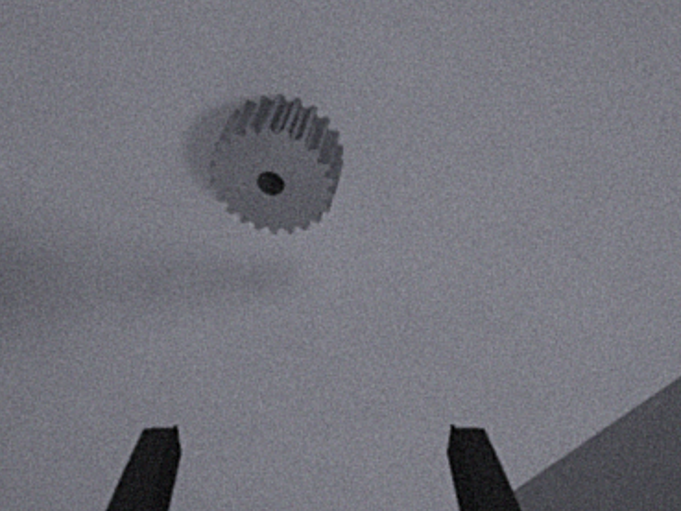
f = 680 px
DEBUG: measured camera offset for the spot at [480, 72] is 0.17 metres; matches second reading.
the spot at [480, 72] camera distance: 0.17 metres
